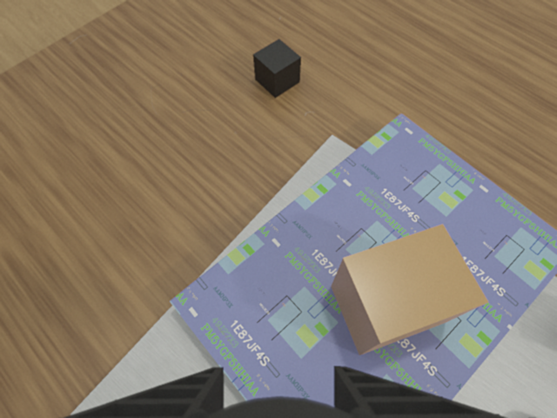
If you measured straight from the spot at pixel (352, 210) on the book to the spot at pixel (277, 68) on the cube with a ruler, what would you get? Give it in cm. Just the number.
12.9
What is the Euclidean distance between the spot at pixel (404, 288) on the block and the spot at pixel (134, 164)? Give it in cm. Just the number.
21.6
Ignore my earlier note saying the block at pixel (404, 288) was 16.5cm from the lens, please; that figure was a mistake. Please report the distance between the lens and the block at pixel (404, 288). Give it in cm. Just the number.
17.9
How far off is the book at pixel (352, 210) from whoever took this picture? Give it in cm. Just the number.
25.4
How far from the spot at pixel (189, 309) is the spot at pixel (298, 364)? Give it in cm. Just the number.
7
